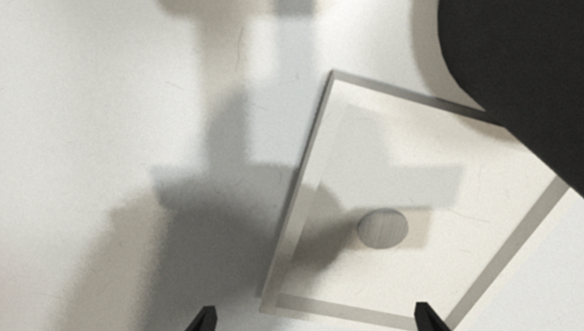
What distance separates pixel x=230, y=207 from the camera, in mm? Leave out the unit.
157
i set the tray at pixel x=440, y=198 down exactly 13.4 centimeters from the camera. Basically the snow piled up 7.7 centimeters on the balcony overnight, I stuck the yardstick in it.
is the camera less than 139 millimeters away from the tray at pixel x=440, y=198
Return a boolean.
True
